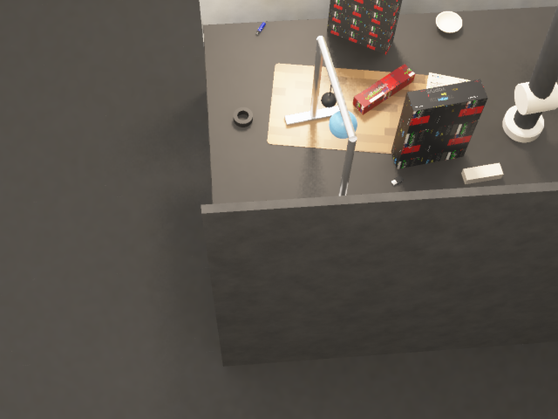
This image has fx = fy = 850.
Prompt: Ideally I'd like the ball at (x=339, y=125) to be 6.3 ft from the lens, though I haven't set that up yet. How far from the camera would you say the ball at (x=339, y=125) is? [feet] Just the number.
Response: 6.6

